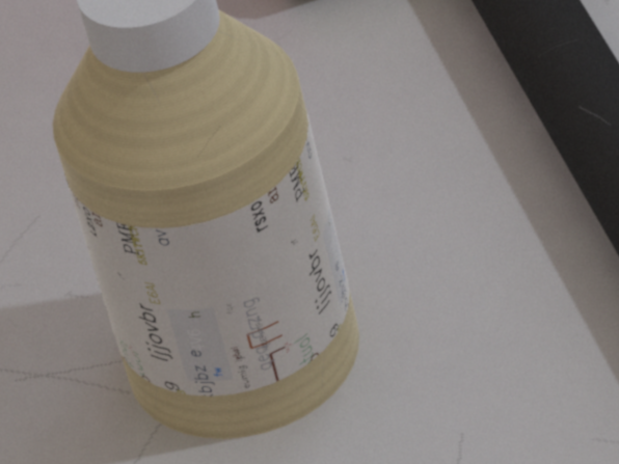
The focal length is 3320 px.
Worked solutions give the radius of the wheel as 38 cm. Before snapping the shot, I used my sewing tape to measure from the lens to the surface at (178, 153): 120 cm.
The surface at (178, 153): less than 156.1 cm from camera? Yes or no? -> yes
